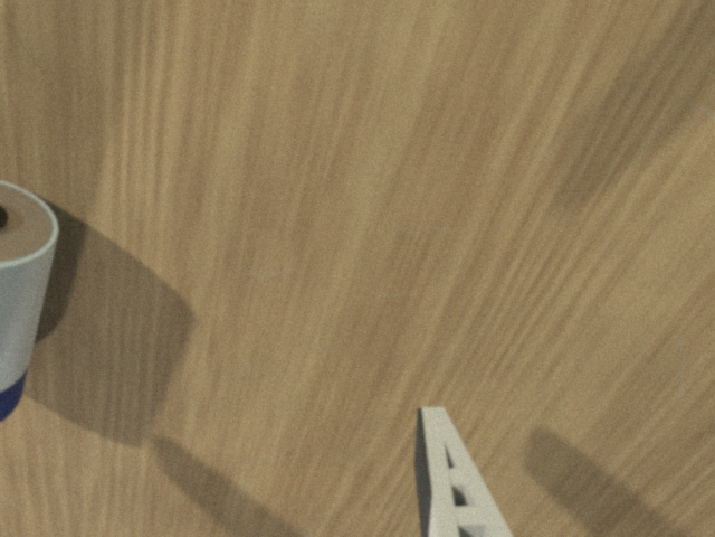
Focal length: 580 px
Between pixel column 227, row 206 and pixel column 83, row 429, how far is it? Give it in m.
It comes to 0.085 m.

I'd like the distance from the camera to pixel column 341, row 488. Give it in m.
Estimated at 0.176 m.

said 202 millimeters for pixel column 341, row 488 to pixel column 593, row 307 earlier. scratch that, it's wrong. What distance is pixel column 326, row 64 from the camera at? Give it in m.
Looks like 0.101 m.

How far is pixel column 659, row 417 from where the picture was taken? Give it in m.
About 0.157 m.

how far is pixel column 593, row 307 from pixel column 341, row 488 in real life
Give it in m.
About 0.093 m apart.

